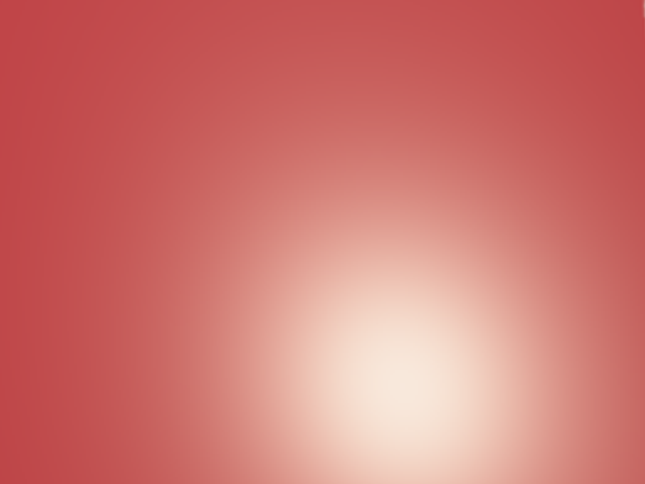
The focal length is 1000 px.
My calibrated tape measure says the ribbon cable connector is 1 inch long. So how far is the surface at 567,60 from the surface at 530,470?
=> About 5.2 inches.
